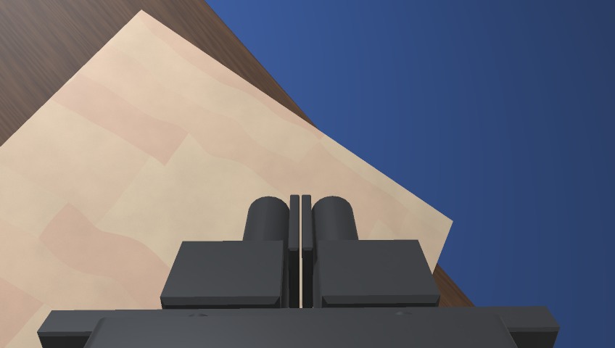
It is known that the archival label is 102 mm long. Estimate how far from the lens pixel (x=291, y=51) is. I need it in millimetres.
1433 mm
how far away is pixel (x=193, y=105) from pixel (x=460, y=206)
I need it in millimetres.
1174 mm
